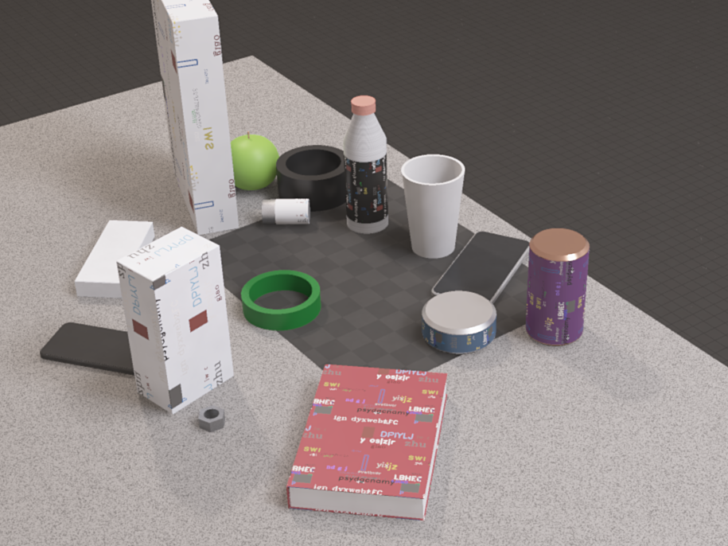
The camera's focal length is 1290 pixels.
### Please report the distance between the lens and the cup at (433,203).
5ft.

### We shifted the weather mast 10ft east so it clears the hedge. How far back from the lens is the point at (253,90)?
7ft.

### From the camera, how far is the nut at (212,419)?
4ft.

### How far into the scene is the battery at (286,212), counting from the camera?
6ft.

